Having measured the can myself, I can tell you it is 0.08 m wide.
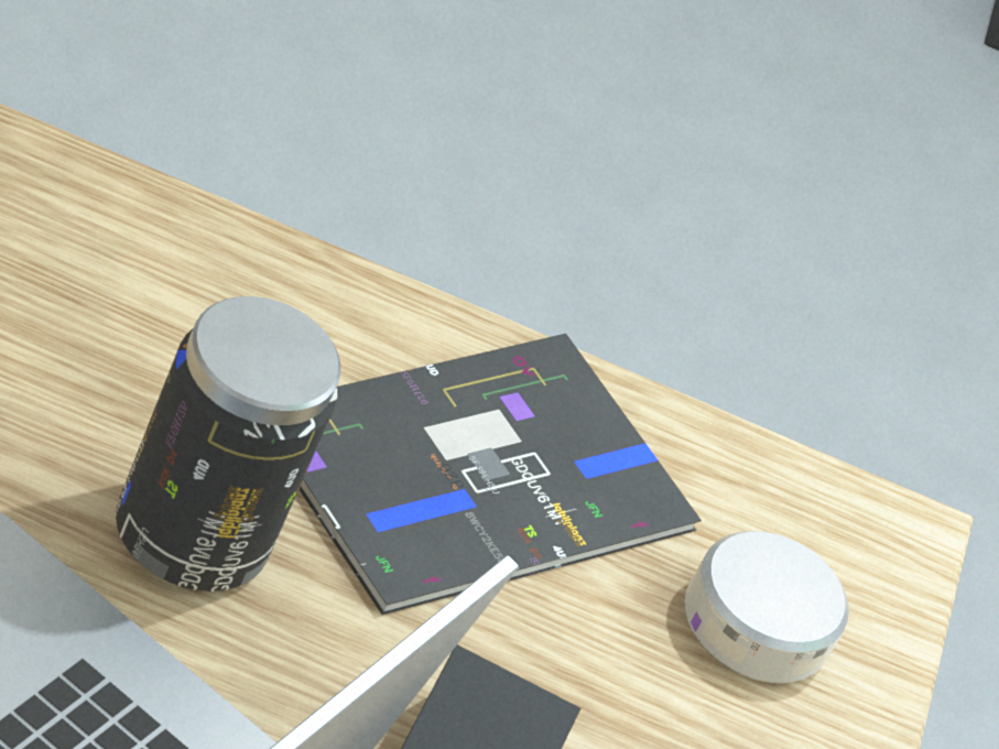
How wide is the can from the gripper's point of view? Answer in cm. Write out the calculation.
Physical span = 8.0 cm (your figure)
So the width is 8.0 cm.
